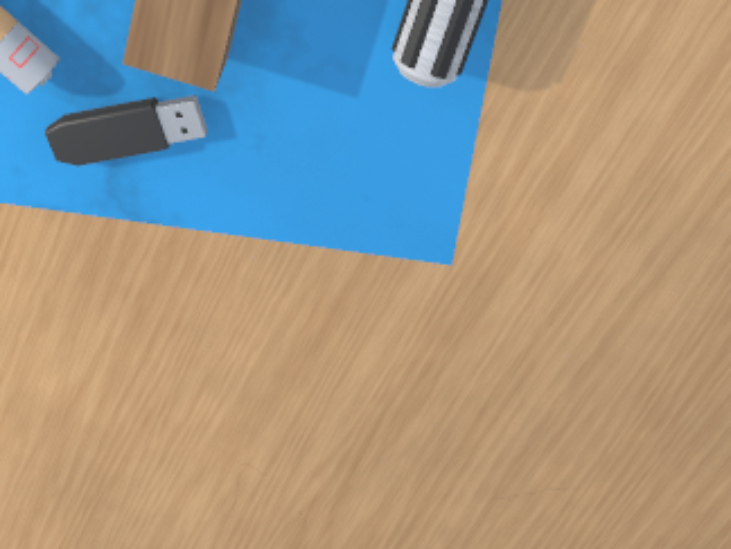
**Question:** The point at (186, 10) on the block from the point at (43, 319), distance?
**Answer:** The Euclidean distance from the point at (186, 10) on the block to the point at (43, 319) measures 135 mm.

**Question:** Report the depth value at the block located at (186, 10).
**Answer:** The block located at (186, 10) has a depth from the camera of 336 mm.

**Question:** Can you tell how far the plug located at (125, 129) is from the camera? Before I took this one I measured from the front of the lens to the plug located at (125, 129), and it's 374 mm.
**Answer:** The camera sees the plug located at (125, 129) at a depth of 374 mm.

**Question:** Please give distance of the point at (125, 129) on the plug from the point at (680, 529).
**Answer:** From the point at (125, 129) on the plug to the point at (680, 529) it is 248 mm.

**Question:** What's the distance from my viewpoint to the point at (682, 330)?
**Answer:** Seen from the camera, the point at (682, 330) lies at a depth of 409 mm.

